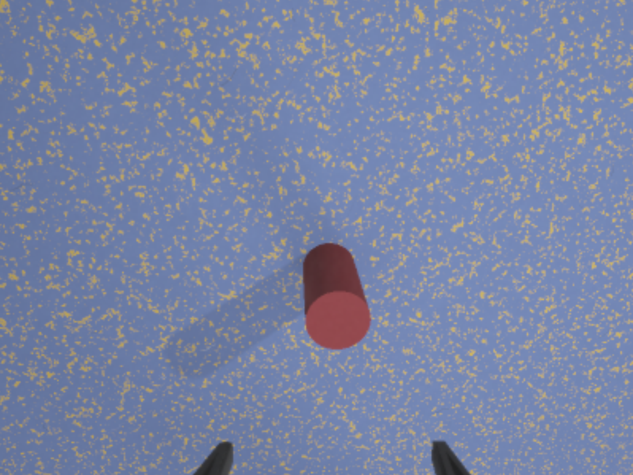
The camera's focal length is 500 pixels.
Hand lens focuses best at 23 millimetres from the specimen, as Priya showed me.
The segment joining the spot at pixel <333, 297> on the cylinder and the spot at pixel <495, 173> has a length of 147 millimetres.
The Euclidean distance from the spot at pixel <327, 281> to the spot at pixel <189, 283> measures 112 millimetres.
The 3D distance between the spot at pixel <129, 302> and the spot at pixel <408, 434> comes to 237 millimetres.
